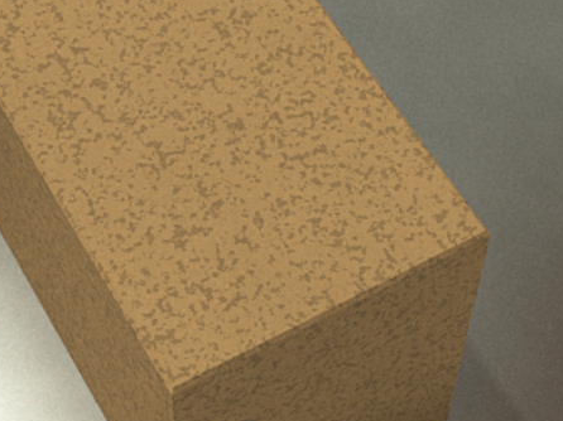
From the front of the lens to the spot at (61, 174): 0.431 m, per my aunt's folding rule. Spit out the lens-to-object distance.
The camera is 0.431 m from the spot at (61, 174).
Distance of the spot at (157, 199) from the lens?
The depth is 0.428 m.
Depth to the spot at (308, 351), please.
0.423 m.
